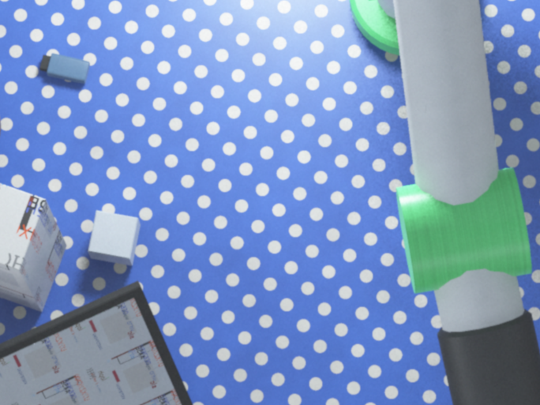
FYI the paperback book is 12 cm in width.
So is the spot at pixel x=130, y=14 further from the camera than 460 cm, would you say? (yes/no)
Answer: No
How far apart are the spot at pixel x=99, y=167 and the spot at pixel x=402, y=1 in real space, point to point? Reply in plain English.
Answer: I'd say 55 cm.
